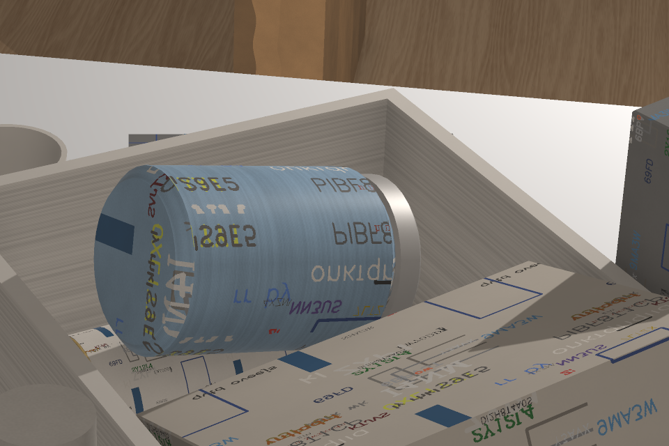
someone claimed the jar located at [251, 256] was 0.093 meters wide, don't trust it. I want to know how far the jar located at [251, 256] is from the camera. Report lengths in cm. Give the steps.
Actual span ≈ 8.5 cm
Opposite edges: (257, 166), (257, 351)
Span in the image = 351 - 166 = 185 px
Focal length ≈ 2360 px
Distance = focal length * actual span / span in the image = 2360 * 8.5 / 185 = 108.4 cm
